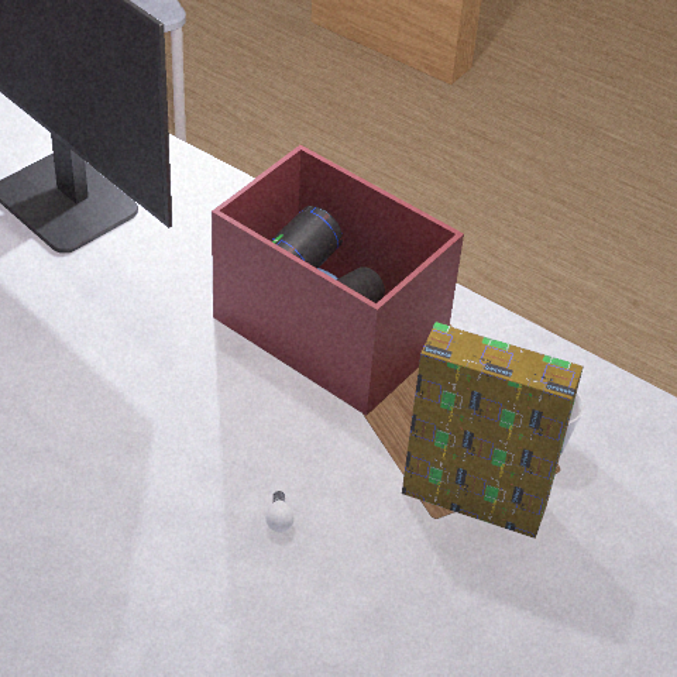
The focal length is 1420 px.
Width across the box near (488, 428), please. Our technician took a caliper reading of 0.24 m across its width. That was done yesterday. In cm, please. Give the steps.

Real span ≈ 24.0 cm (from the question)
There's nothing to calculate: the width is 24.0 cm.
